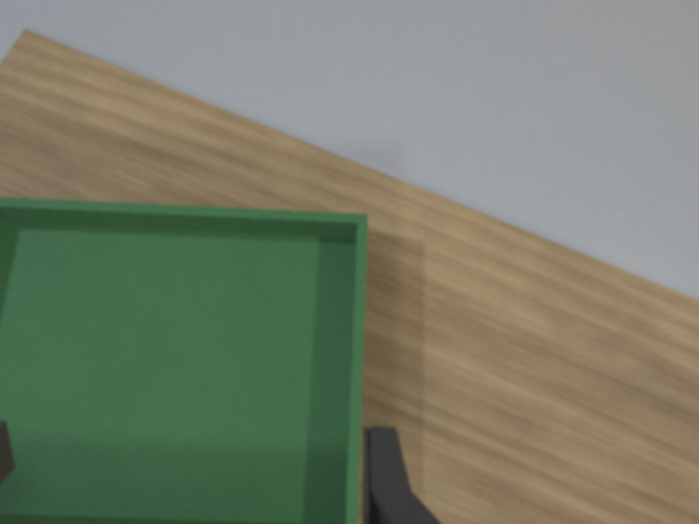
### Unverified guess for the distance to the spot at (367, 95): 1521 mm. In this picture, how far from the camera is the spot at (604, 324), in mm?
334 mm

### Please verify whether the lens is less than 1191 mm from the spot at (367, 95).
yes

